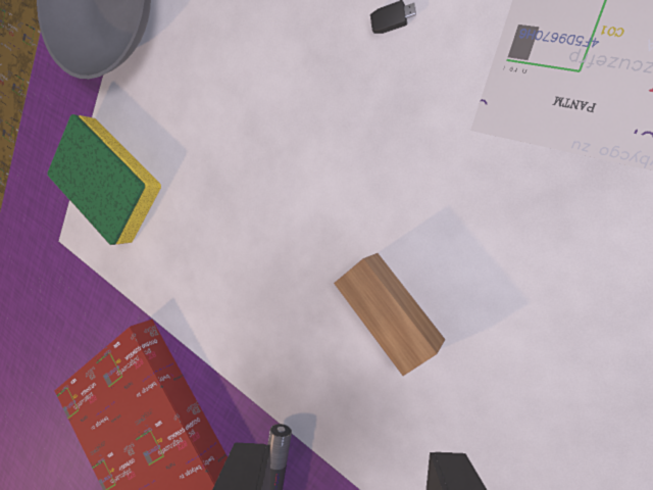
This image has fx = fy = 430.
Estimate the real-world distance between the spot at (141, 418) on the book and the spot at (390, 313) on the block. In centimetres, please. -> 27.4
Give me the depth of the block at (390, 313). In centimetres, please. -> 28.2
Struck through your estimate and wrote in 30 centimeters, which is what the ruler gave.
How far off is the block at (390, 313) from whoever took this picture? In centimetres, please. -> 30
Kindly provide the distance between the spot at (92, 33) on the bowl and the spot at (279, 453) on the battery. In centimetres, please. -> 44.4
